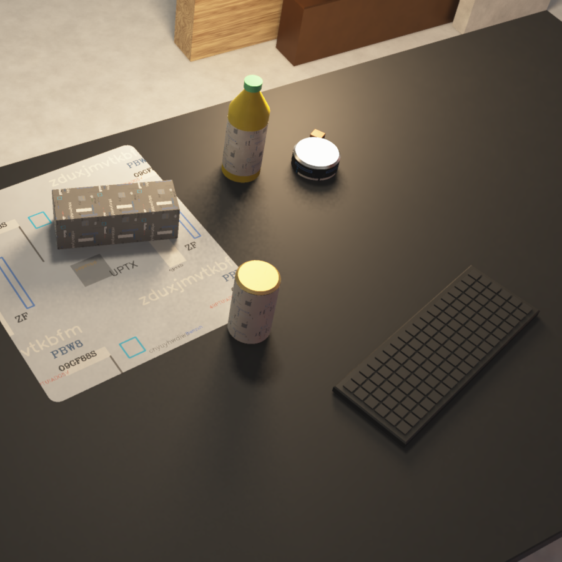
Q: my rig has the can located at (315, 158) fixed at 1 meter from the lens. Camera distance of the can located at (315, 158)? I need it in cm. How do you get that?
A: Depth = 100.0 cm, as given
So the depth is 100.0 cm.
